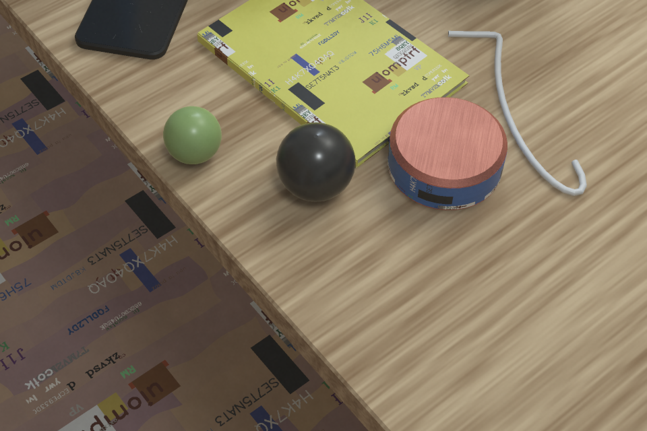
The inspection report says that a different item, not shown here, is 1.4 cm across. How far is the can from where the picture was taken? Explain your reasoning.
True span ≈ 8.3 cm
Edge pixels: (389, 147), (505, 160)
Span in the image = √((505 − 389)² + (160 − 147)²) = 117 px
Focal length ≈ 1040 px
Distance from the camera = focal length × true span ÷ span in the image = 1040 × 8.3 ÷ 117 = 73.8 cm
